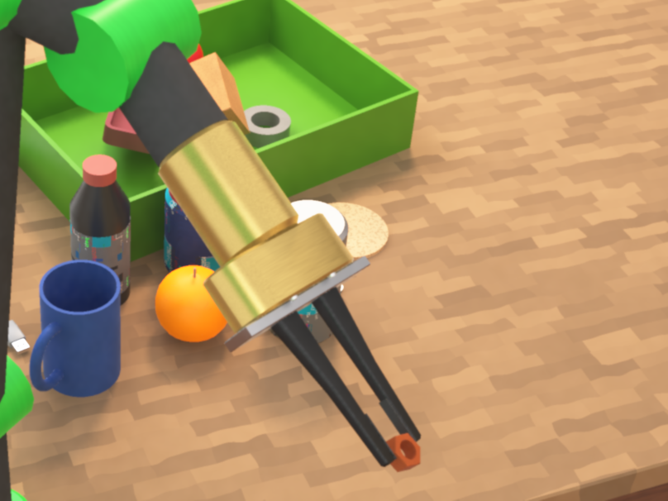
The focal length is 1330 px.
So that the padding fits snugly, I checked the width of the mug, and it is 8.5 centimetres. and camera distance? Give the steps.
Physical size = 8.5 cm (given)
Edges: (41, 323), (119, 333)
Size in the image = sqrt((119 - 41)**2 + (333 - 323)**2) = 79 px
Distance from the camera = focal length * physical size / size in the image = 1330 * 8.5 / 79 = 143.1 cm
